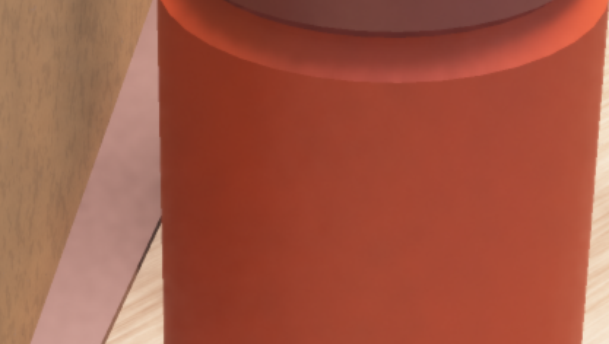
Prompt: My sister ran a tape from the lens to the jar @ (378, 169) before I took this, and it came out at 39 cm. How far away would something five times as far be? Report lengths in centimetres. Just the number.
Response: 195

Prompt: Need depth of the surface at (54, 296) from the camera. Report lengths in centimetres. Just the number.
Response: 49.8

